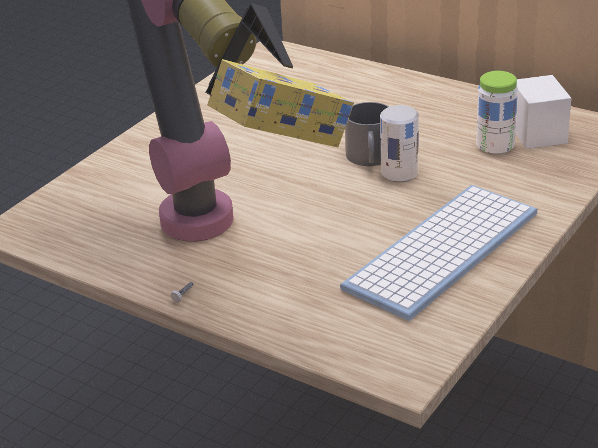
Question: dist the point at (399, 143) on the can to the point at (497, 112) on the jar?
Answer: 0.6 ft

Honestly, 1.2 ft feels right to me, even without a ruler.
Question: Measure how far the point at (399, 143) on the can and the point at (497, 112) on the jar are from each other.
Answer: 0.6 ft

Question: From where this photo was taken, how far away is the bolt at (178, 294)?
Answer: 5.9 ft

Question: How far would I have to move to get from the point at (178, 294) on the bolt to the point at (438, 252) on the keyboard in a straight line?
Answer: 1.4 ft

